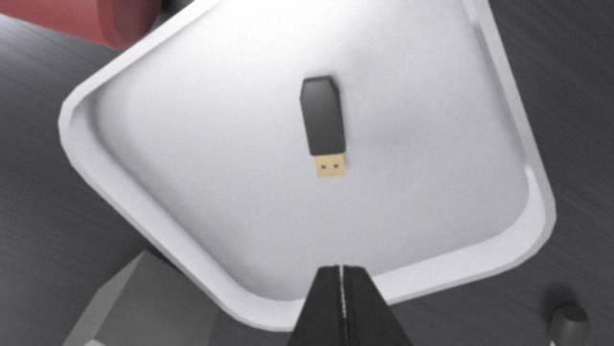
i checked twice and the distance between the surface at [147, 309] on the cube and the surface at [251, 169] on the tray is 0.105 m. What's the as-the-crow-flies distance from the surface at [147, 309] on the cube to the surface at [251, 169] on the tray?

0.105 m

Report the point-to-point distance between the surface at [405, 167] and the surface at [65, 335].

0.3 m

